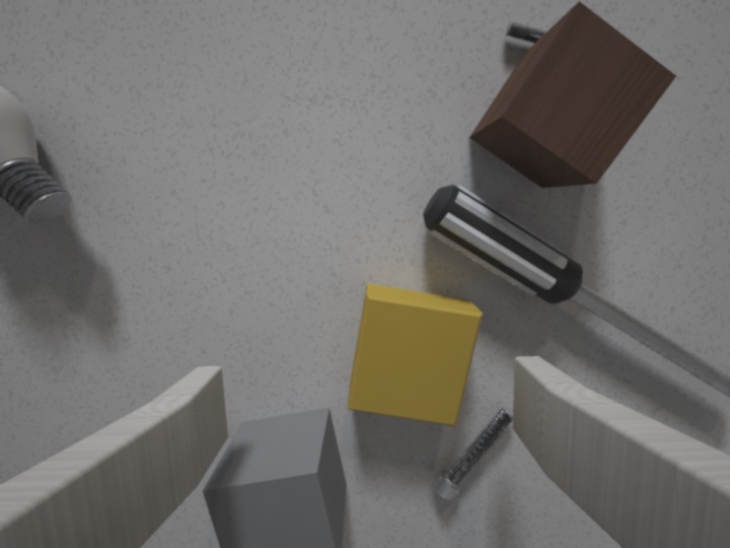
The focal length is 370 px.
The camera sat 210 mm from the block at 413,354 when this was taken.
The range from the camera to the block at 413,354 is 210 mm.
